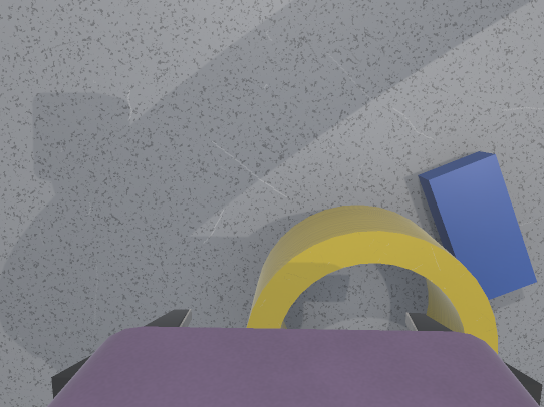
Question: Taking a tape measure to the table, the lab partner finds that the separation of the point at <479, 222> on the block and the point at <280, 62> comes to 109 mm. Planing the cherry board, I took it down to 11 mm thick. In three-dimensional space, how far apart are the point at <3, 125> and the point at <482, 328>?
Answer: 215 mm

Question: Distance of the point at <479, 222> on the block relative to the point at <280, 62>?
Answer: 109 mm

